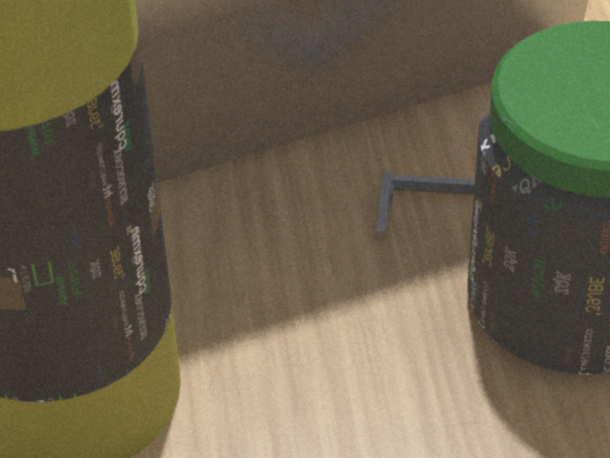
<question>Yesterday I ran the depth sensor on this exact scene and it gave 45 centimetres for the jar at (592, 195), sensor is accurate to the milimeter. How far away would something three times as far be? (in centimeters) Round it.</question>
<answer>135 centimetres</answer>
